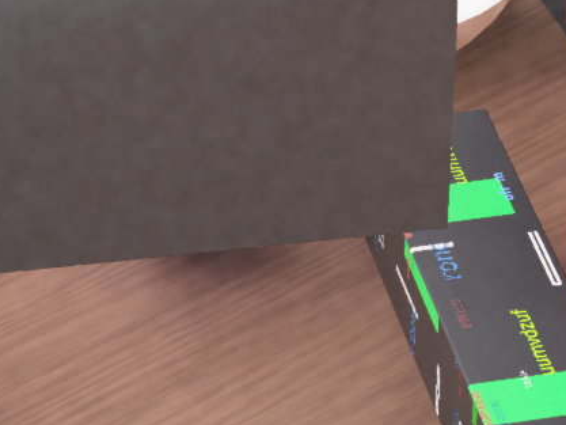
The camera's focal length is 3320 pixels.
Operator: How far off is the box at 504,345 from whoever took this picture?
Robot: The camera depth at the box at 504,345 is 101.9 centimetres.
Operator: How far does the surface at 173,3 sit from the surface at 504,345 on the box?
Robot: The surface at 504,345 on the box and the surface at 173,3 are 17 centimetres apart.
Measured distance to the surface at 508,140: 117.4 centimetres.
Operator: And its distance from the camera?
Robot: The distance from the camera to the surface at 508,140 is 117.4 centimetres.
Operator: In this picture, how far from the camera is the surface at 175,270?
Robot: The surface at 175,270 sits 111.2 centimetres from the camera.
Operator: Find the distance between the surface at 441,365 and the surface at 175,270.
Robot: The 3D distance between the surface at 441,365 and the surface at 175,270 comes to 11.8 centimetres.
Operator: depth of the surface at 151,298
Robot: The surface at 151,298 is at a depth of 110 centimetres.
